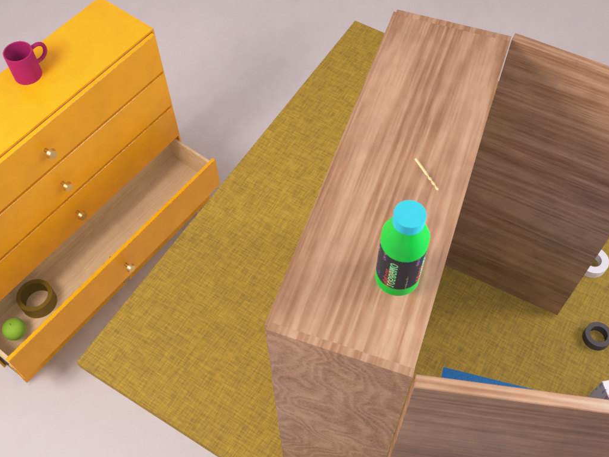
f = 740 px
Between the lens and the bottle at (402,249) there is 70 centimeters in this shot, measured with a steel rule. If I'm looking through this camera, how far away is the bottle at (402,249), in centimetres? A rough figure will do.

70 centimeters

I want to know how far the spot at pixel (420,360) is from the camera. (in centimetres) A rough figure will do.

139 centimeters

